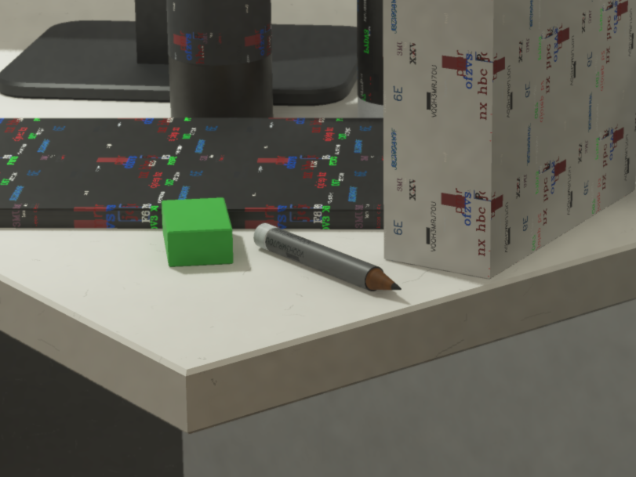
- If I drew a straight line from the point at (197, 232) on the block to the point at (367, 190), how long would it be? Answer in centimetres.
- about 11.9 cm
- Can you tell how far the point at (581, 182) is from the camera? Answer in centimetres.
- about 115.2 cm
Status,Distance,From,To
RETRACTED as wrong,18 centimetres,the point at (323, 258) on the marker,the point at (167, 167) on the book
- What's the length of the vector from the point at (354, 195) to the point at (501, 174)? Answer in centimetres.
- about 12.2 cm
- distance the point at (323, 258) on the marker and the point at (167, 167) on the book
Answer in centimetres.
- about 17 cm
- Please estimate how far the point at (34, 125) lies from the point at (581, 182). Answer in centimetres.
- about 33.2 cm
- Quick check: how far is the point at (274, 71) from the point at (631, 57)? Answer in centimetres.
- about 30.3 cm
